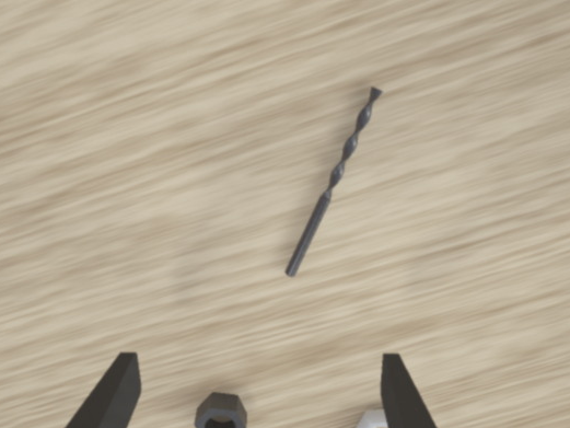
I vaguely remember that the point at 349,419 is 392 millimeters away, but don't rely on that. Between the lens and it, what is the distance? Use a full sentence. Seen from the camera, the point at 349,419 lies at a depth of 188 millimeters.
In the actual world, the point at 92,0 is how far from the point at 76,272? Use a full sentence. The straight-line distance between the point at 92,0 and the point at 76,272 is 82 millimeters.
